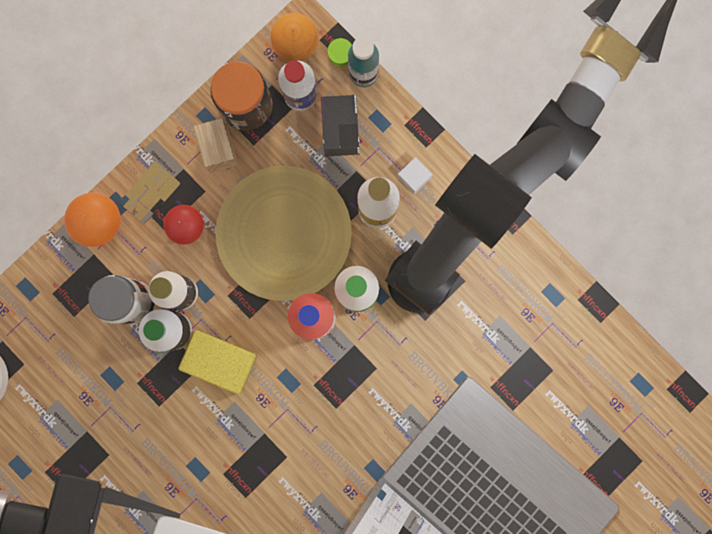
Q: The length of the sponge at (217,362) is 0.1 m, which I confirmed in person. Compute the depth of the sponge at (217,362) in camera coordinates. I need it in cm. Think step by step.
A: Actual size ≈ 10.0 cm, as given
Edge pixels: (187, 349), (248, 375)
Size in the image = √((248 - 187)² + (375 - 349)²) = 66 px
Focal length ≈ 1040 px
Distance from the camera = focal length · actual size / size in the image = 1040 · 10.0 / 66 = 157.6 cm
